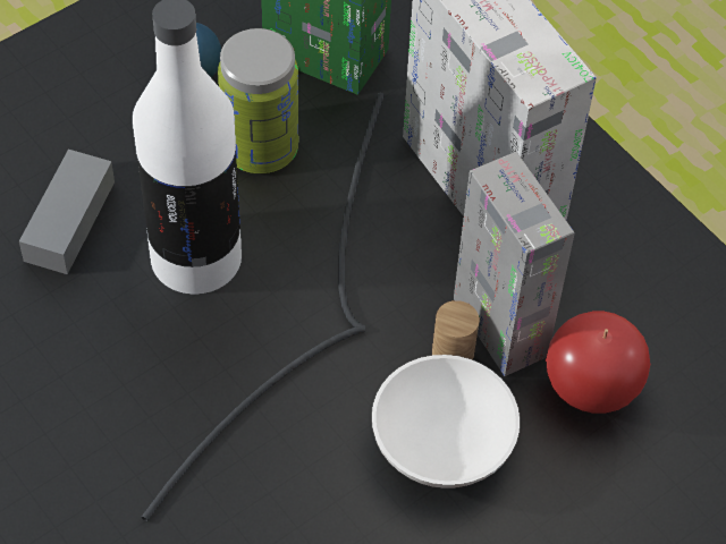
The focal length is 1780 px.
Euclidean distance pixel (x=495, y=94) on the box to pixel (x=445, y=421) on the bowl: 0.26 m
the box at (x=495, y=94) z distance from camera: 1.36 m
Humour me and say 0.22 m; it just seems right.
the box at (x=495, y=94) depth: 1.36 m
